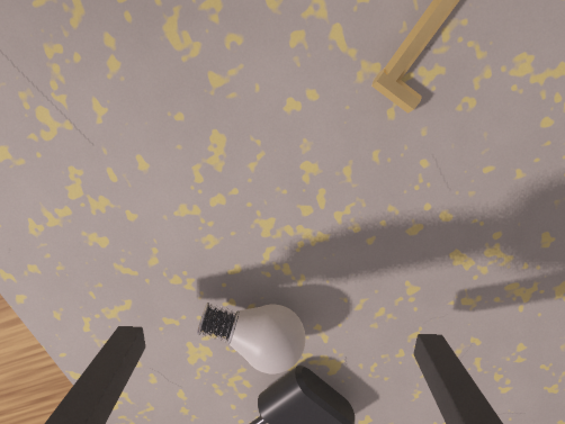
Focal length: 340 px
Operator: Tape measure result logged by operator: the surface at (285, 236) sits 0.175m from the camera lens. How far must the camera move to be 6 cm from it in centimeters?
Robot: 11.5 cm
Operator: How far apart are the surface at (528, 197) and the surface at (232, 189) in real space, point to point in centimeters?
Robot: 14.4 cm
